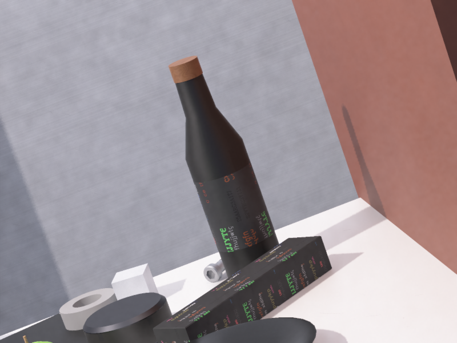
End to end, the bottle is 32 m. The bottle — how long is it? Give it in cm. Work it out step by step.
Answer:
32 m can't be right, so I'll go by the picture.
Distance from the camera ≈ 180.8 cm
Endpoints: (181, 59), (253, 260)
Apparent span = sqrt((253 - 181)^2 + (260 - 59)^2) = 214 px
Focal length ≈ 1840 px
True span = distance from the camera * apparent span / focal length = 180.8 * 214 / 1840 = 21.0 cm
